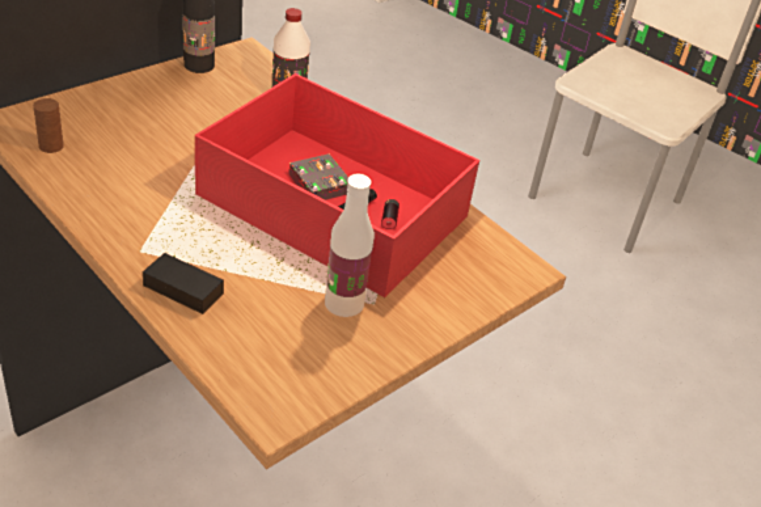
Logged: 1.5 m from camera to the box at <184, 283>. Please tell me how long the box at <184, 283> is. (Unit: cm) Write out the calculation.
Depth ≈ 150.0 cm (as stated)
Endpoints: (148, 266), (218, 299)
Size in the image = √((218 - 148)² + (299 - 266)²) = 77 px
Focal length ≈ 950 px
True size = depth × size in the image / focal length = 150.0 × 77 / 950 = 12.2 cm
